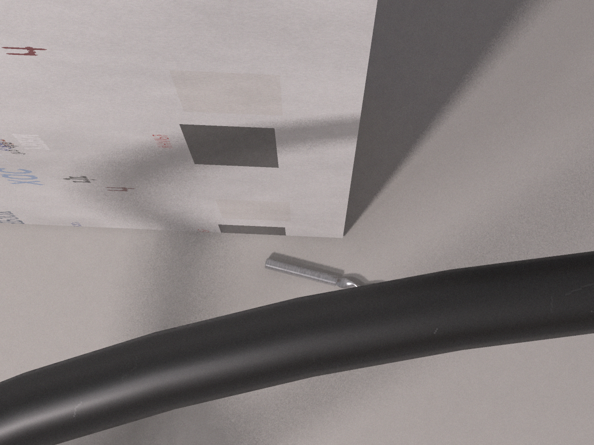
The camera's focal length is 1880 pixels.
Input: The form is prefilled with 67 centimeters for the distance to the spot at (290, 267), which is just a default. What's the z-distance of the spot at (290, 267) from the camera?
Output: 55.8 centimeters.
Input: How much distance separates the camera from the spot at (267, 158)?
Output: 42 centimeters.
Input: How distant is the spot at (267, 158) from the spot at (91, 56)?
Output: 10.5 centimeters.
